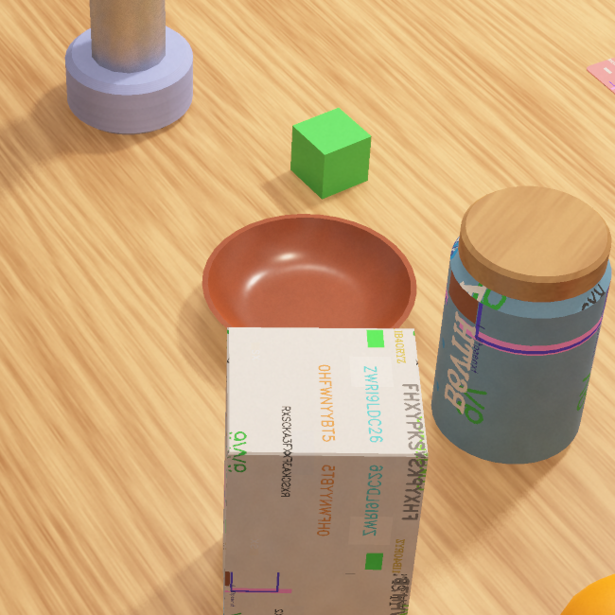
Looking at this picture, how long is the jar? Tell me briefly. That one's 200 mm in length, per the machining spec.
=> 200 mm.
